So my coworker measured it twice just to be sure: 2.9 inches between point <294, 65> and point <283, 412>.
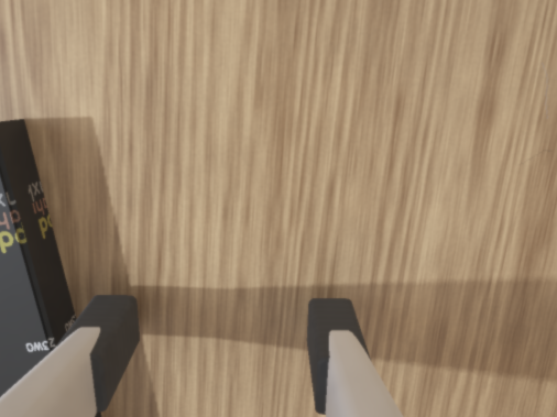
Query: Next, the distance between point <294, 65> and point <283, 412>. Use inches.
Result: Straight line: 2.9 inches.
